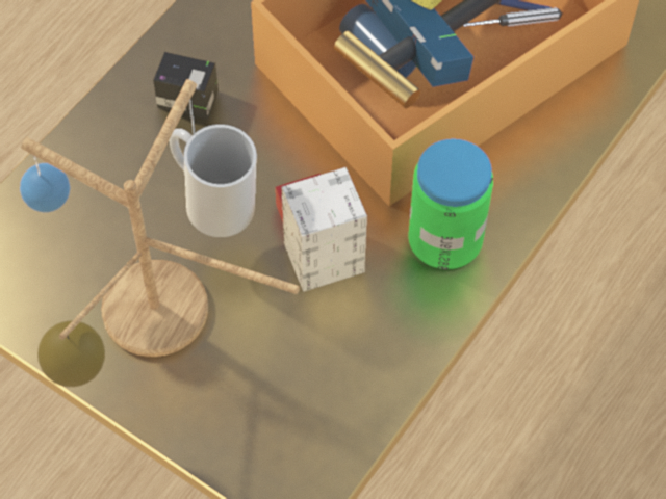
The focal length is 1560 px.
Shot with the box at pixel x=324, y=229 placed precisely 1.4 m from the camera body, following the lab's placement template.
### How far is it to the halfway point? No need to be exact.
0.7 m

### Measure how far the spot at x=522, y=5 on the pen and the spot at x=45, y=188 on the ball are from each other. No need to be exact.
0.6 m

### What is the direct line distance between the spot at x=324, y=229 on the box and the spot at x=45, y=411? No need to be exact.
0.9 m

